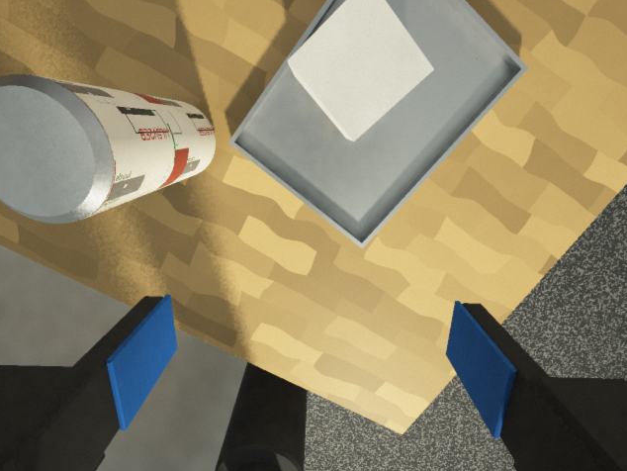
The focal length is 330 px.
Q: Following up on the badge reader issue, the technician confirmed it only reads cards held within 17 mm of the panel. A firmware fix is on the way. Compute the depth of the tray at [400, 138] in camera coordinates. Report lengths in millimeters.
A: 236 millimetres
